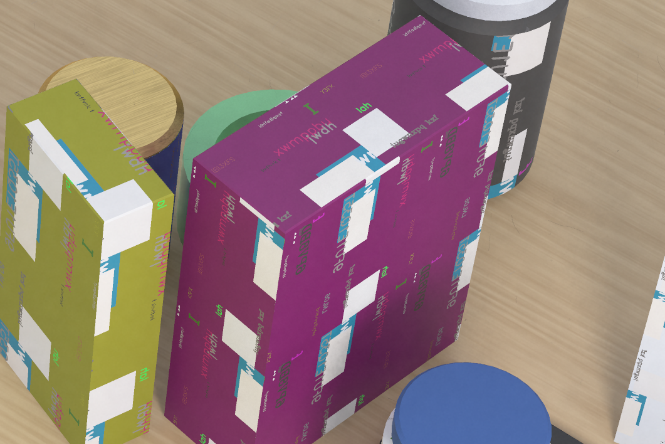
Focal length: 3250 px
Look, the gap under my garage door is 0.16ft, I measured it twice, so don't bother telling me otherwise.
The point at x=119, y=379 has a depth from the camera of 5ft.
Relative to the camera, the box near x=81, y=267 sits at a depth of 5ft.
